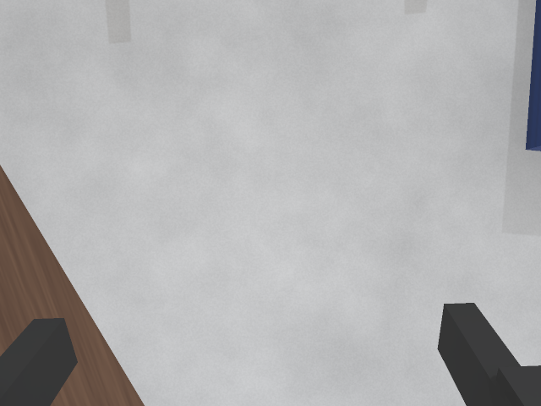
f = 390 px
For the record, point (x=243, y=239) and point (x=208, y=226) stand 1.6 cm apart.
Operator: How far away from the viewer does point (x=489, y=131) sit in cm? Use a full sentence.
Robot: The range from the camera to point (x=489, y=131) is 17 cm.
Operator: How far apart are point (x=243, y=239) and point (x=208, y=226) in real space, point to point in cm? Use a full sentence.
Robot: Going straight from point (x=243, y=239) to point (x=208, y=226) covers 1.6 cm.
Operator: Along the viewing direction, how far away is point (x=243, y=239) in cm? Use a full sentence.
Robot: Seen from the camera, point (x=243, y=239) lies at a depth of 17 cm.
